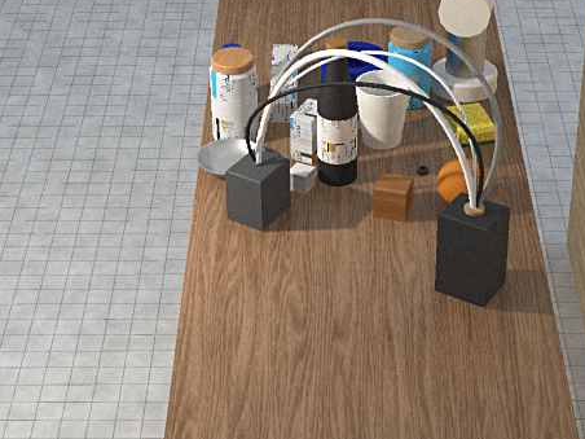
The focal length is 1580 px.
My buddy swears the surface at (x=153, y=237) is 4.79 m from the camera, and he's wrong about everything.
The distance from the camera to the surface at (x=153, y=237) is 3.46 m.
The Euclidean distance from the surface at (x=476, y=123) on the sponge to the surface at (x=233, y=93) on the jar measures 0.39 m.
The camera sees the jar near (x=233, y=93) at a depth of 2.42 m.
